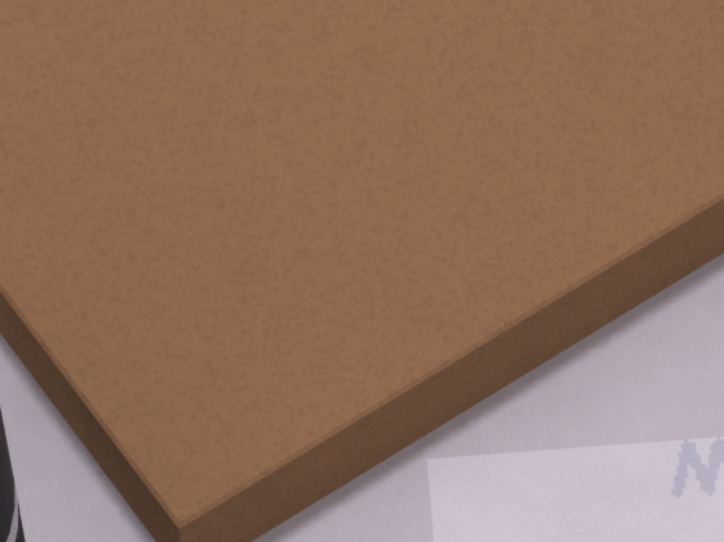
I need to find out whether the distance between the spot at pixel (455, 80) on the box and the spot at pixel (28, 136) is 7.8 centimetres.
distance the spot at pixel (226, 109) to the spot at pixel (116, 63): 2.5 centimetres
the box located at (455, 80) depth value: 98.4 centimetres
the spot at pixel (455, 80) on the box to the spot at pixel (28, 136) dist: 8.5 centimetres
